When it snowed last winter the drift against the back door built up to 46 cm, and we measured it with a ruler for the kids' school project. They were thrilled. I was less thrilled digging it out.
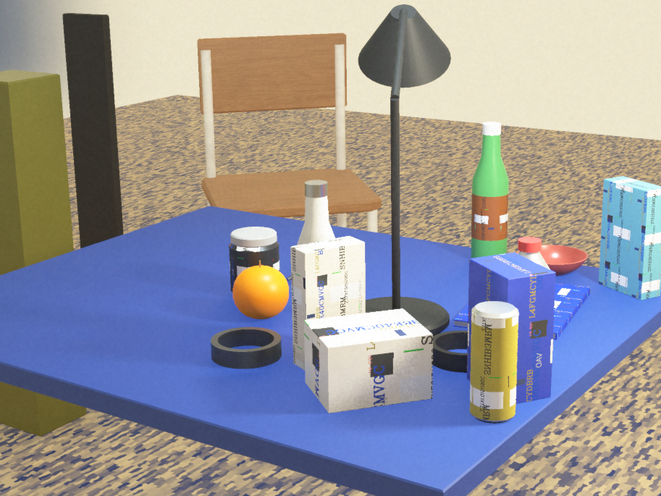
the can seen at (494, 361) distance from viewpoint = 134 cm
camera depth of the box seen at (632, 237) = 177 cm
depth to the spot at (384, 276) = 191 cm
